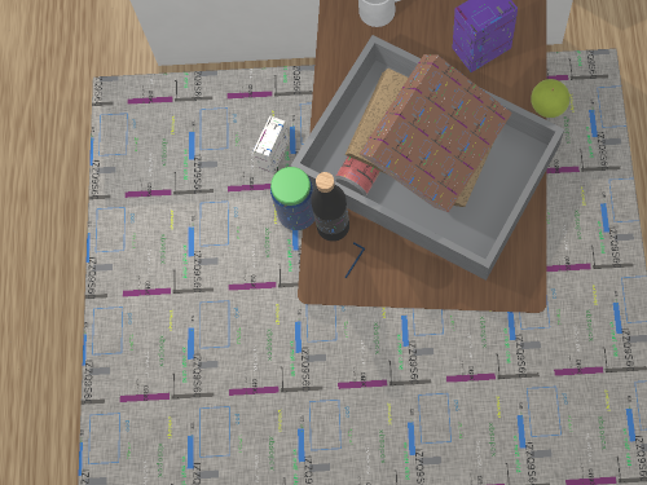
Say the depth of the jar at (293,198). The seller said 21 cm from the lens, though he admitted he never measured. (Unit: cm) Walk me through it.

True span ≈ 6.5 cm
Opposite edges: (273, 199), (311, 197)
Apparent span = sqrt((311 - 273)^2 + (199 - 197)^2) = 38 px
Focal length ≈ 1220 px
Distance from the camera = focal length * true span / apparent span = 1220 * 6.5 / 38 = 208.7 cm
